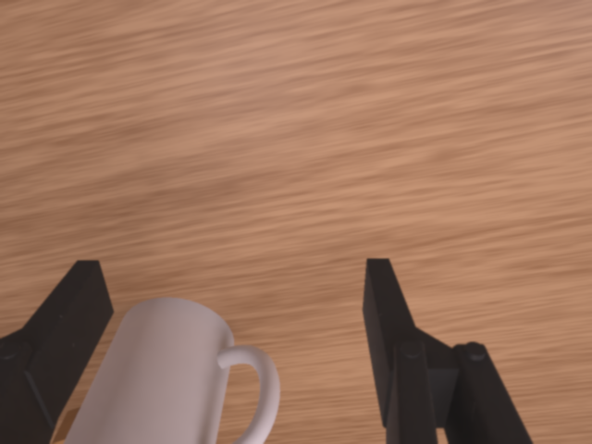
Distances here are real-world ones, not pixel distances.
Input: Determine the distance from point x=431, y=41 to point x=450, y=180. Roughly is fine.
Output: 7 centimetres.
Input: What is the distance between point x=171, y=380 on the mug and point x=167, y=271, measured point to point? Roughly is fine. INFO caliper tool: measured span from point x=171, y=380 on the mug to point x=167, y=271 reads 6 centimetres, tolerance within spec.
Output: 6 centimetres.
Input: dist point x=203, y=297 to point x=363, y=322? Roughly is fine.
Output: 10 centimetres.
